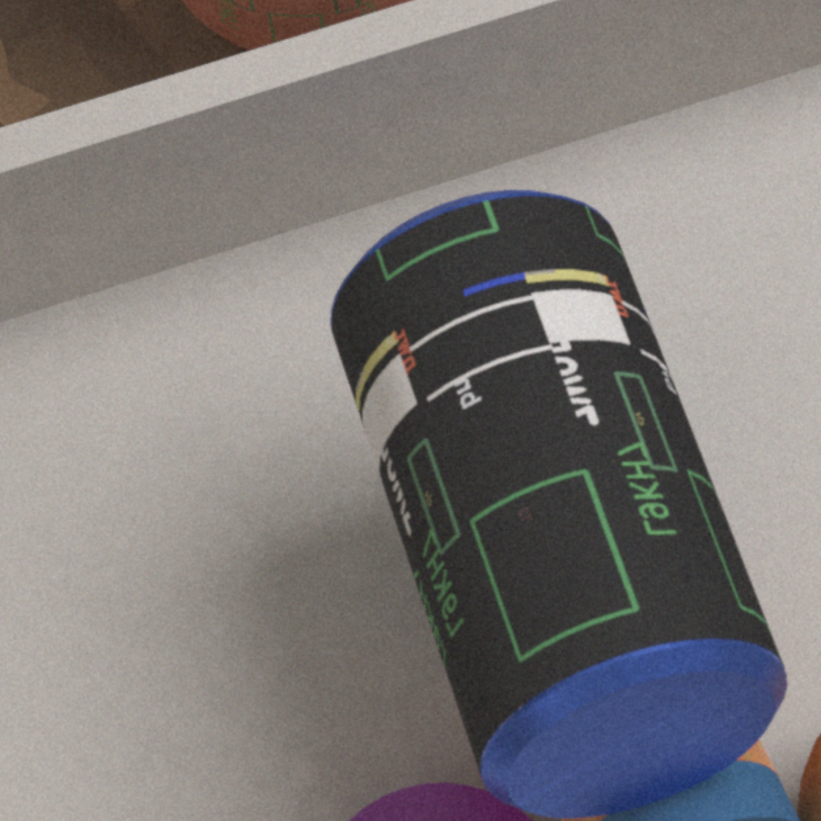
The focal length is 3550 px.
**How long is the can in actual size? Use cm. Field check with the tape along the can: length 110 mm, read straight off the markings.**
I'll go with the given 11 cm.

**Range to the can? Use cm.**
58.9 cm from the camera.

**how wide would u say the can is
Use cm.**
5.3 cm

